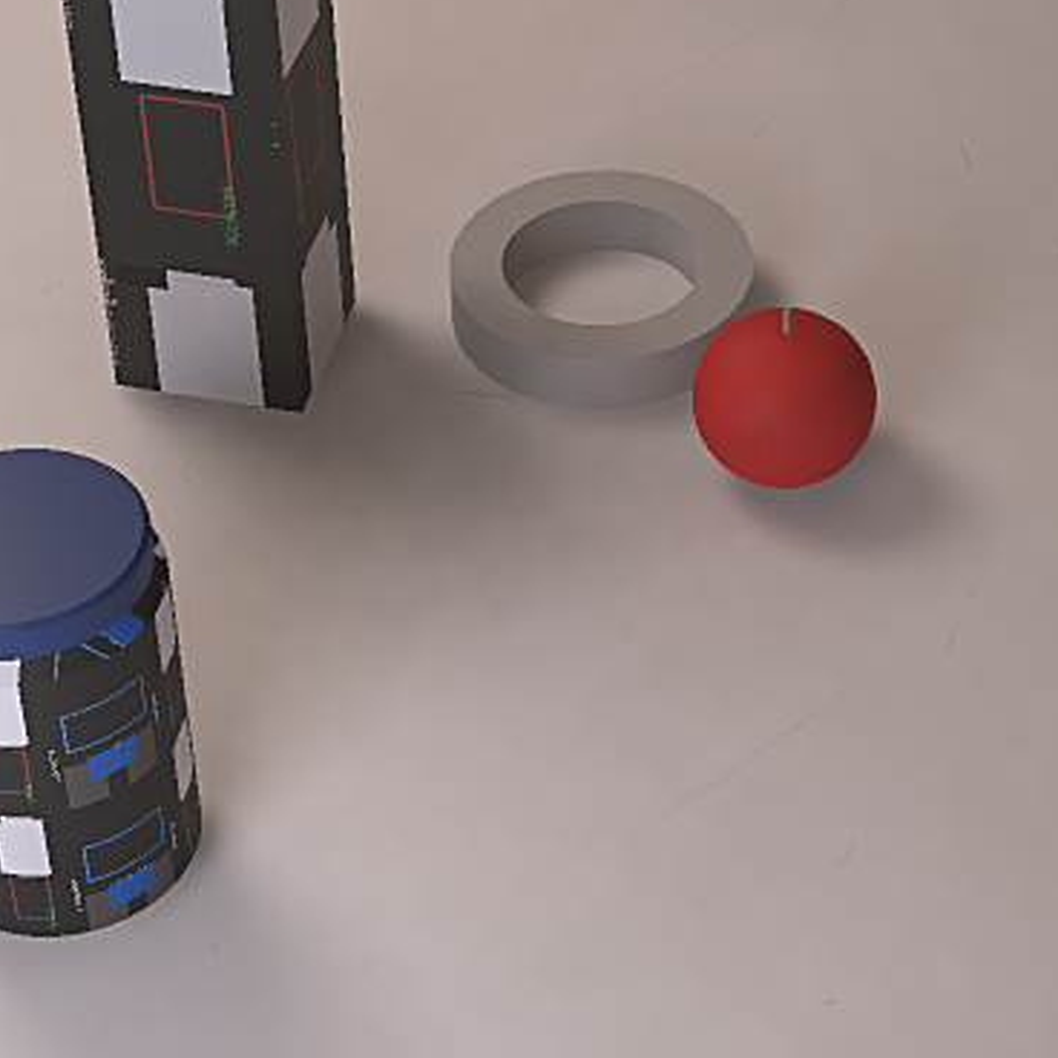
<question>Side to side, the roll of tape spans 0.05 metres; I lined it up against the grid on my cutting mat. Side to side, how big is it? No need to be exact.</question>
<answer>0.05 metres</answer>
